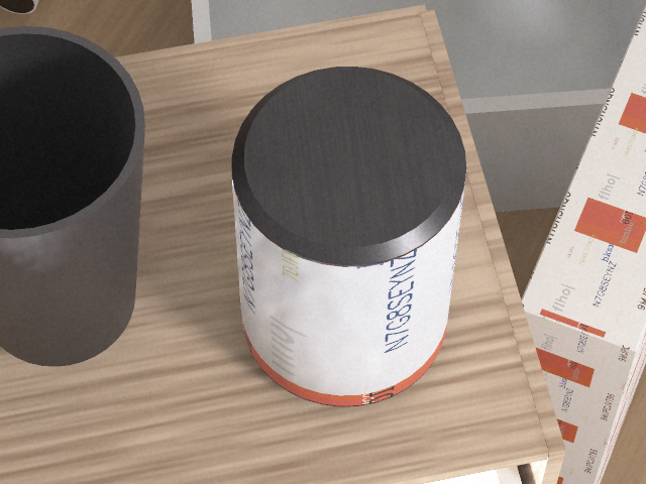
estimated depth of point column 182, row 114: 749 mm.
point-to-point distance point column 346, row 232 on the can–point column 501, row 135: 614 mm.
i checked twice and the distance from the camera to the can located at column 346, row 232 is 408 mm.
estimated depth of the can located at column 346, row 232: 408 mm.
